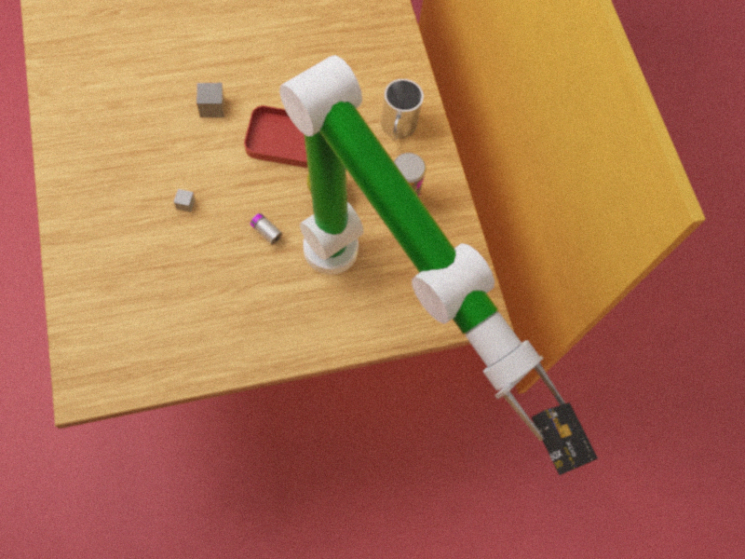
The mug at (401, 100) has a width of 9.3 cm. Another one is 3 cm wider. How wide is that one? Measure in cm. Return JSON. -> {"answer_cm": 12.3}
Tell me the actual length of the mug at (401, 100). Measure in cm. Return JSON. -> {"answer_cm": 15.1}
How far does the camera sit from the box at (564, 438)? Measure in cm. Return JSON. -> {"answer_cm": 134.7}
